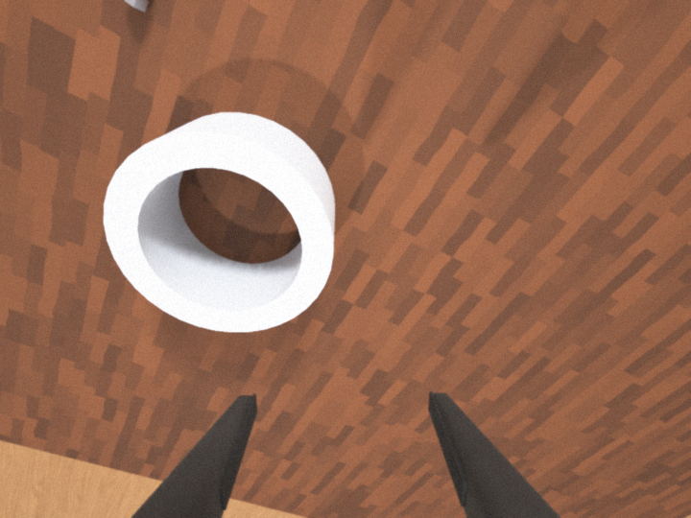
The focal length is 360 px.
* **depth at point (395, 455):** 337 millimeters
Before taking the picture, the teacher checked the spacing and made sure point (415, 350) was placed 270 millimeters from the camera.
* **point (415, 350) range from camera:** 270 millimeters
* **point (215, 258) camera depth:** 223 millimeters
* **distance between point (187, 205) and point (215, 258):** 35 millimeters
